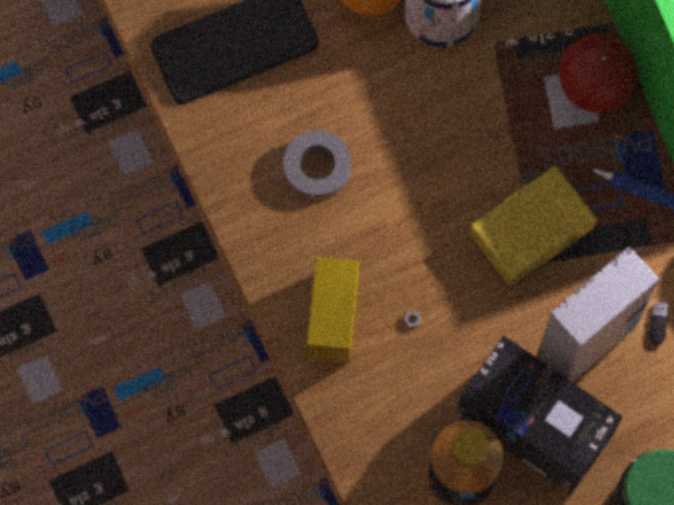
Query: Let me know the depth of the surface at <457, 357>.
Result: 7.5 ft
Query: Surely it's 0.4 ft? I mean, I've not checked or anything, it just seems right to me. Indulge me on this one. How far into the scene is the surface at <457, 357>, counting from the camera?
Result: 7.5 ft
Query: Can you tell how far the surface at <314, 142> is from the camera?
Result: 7.6 ft
